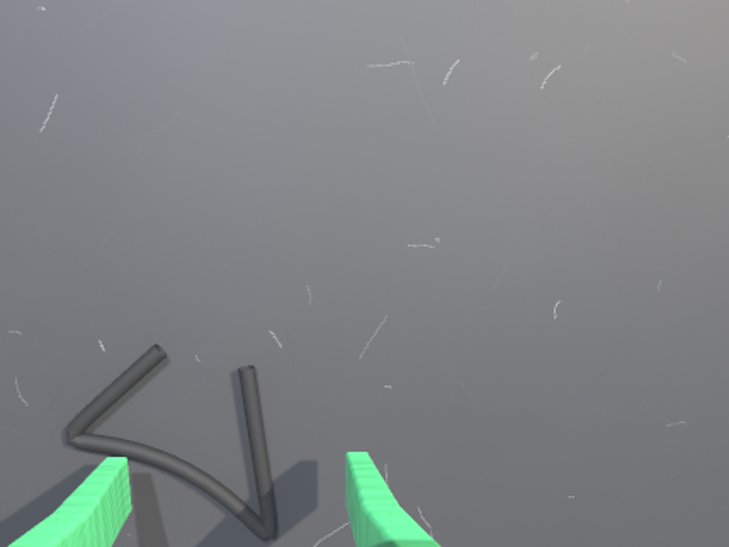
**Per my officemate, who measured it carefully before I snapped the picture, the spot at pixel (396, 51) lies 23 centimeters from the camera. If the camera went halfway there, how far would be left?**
That comes to 11.5 centimeters.

